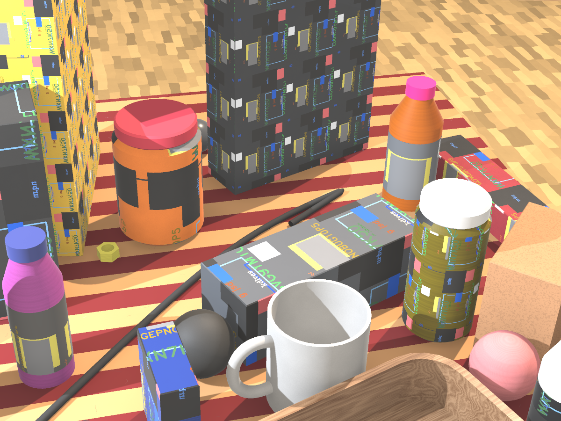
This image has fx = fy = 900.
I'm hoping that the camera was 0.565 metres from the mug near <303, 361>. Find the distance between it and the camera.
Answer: 0.665 metres
